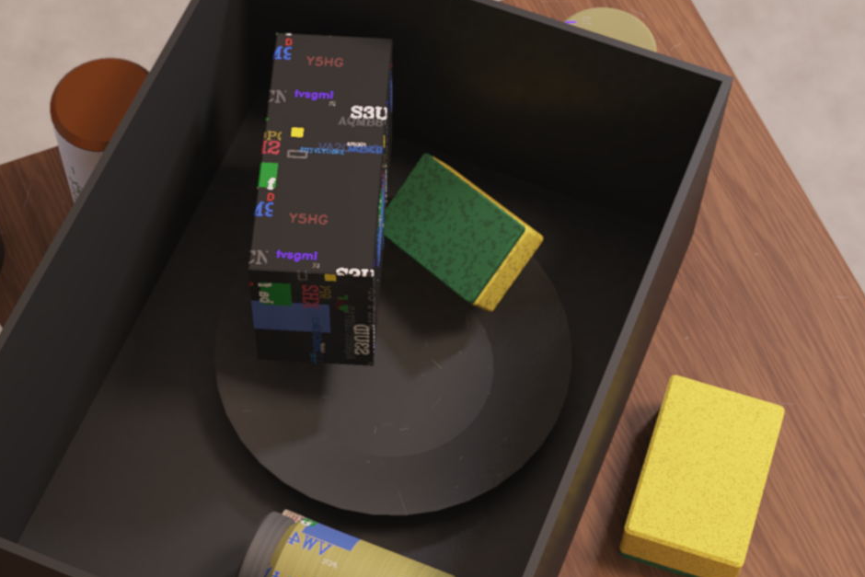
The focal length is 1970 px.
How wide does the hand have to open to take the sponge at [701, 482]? About 2.7 in
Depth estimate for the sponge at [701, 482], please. About 43.7 in
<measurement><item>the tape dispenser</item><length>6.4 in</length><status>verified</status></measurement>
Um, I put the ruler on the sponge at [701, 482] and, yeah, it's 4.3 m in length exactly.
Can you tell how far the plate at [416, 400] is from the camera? About 46.1 in
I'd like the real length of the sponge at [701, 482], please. That 4.3 m doesn't fit this picture. I'd estimate 4.3 in.
